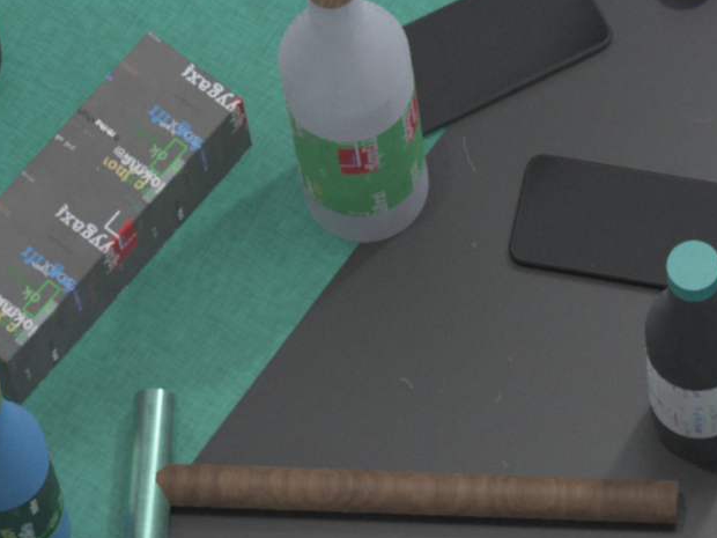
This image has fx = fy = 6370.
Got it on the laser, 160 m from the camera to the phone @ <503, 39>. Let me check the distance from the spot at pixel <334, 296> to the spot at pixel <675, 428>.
0.23 m
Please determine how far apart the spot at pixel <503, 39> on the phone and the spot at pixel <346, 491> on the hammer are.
0.31 m
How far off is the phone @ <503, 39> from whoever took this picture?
That 160 m doesn't fit this picture. I'd estimate 3.87 m.
